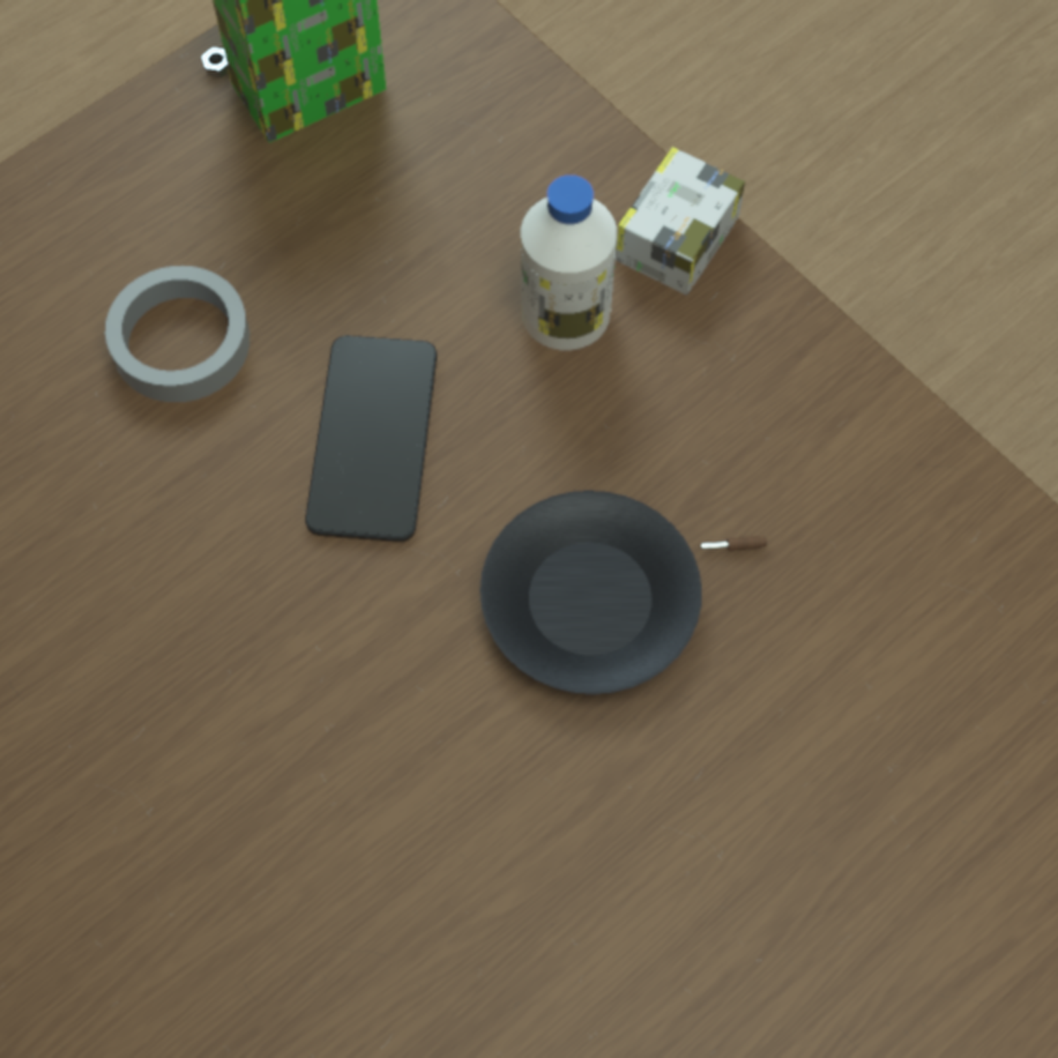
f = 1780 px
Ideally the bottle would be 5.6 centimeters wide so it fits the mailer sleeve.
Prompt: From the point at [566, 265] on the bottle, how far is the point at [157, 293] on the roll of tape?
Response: roughly 30.8 centimeters

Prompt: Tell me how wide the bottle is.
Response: Just about 6.3 centimeters.

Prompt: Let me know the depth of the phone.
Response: Depth: 123.3 centimeters.

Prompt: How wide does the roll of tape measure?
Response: I'd estimate 9.6 centimeters.

